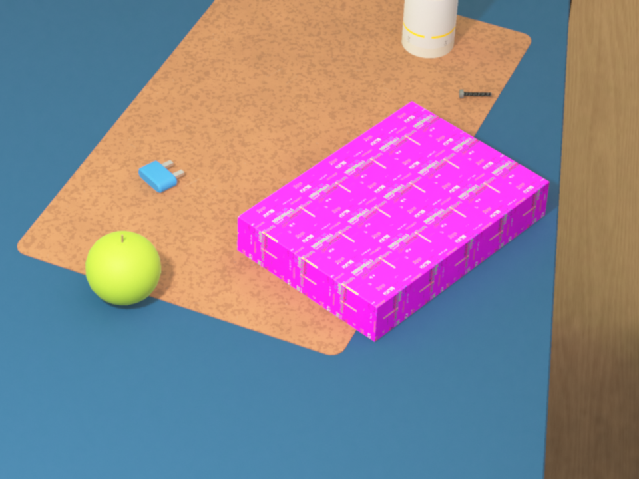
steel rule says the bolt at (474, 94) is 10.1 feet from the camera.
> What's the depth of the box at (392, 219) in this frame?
9.2 feet
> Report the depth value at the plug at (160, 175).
9.5 feet
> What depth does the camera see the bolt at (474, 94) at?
10.1 feet
